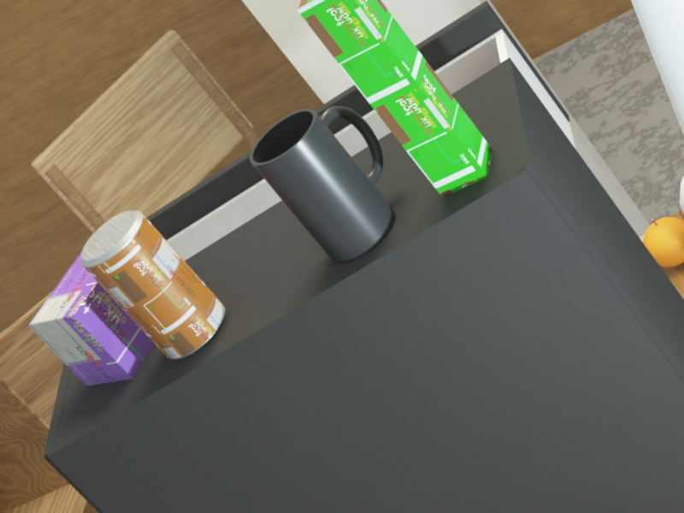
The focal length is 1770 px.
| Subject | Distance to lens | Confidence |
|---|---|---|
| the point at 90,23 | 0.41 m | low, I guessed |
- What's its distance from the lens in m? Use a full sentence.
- The z-distance from the camera to the point at 90,23 is 4.8 m.
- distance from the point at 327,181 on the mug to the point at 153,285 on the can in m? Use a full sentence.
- In the real scene, the point at 327,181 on the mug and the point at 153,285 on the can are separated by 0.18 m, point to point.
